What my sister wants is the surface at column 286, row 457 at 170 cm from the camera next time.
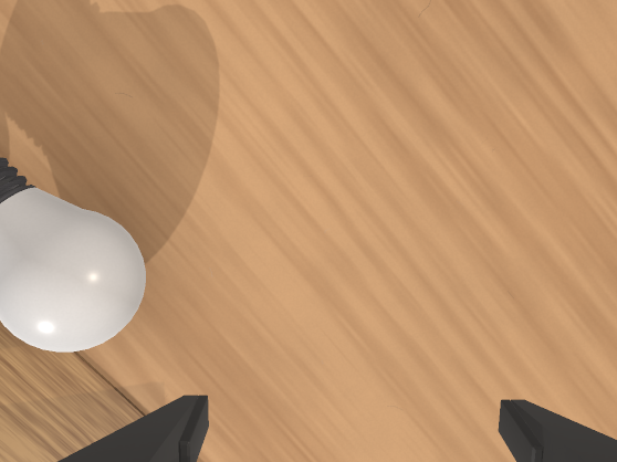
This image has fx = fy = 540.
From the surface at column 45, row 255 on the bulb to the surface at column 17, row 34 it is 9 cm.
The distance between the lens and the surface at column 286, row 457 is 21 cm.
